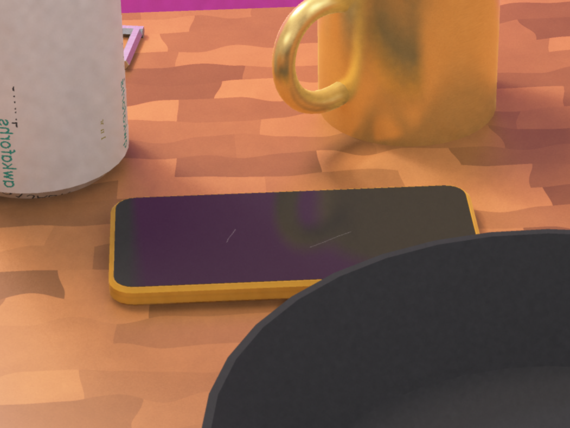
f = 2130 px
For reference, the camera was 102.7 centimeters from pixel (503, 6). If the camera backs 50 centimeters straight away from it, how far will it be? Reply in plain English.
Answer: Going by the figure you gave, it's 152.7 centimeters.
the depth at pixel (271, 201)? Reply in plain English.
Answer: Along the camera's viewing axis, pixel (271, 201) is 85.7 centimeters out.
